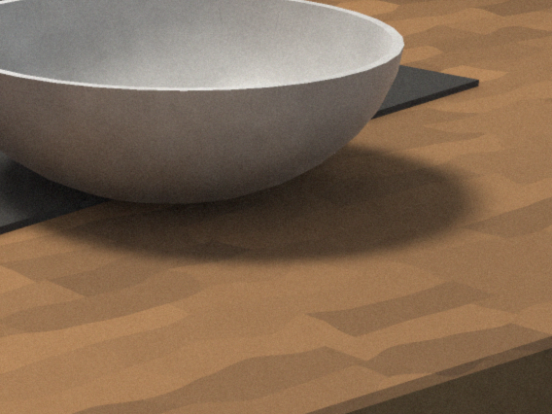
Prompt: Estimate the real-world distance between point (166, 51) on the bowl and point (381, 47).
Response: about 7.8 centimetres

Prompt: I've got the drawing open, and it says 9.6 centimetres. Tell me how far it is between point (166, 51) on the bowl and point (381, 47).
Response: 9.6 centimetres

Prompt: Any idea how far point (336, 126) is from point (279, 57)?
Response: about 11 centimetres

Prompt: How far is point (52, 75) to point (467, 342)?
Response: about 26.2 centimetres

